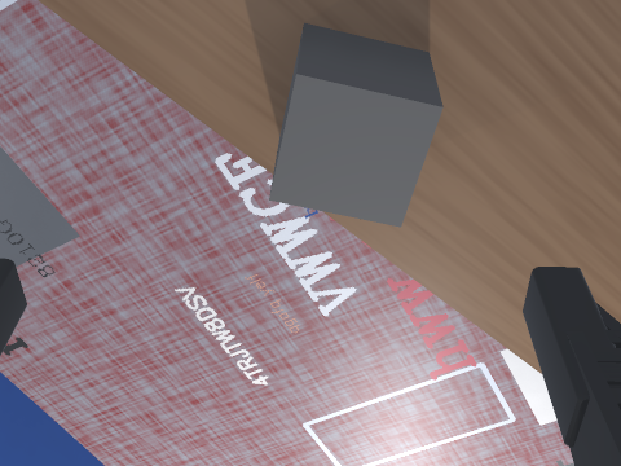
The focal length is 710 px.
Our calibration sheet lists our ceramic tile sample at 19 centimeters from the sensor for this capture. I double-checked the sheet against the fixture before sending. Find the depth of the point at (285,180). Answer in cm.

Approximately 26.1 centimeters.

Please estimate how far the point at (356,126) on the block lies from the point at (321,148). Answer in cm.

Approximately 1.5 centimeters.

